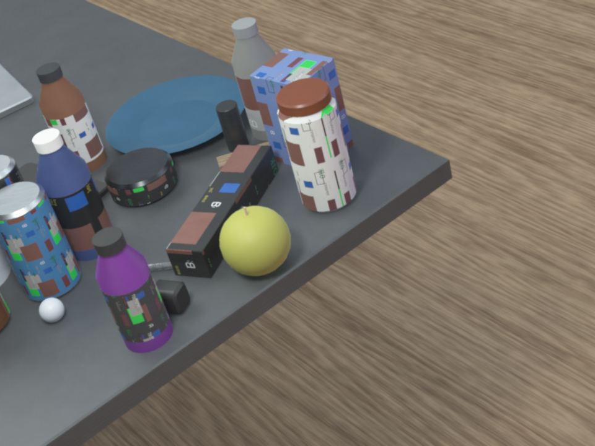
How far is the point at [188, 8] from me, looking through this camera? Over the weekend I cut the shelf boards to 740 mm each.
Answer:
about 3346 mm
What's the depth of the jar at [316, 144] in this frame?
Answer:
about 1138 mm
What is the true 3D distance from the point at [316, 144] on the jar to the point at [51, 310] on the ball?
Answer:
about 331 mm
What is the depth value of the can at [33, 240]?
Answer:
about 1134 mm
